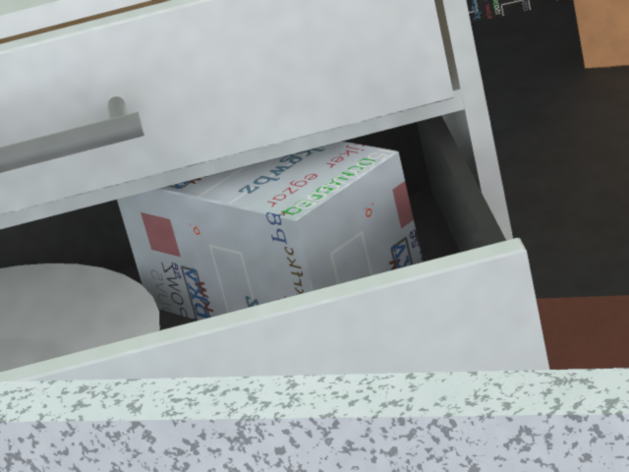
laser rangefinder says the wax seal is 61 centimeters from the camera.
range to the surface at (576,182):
318.5 centimeters
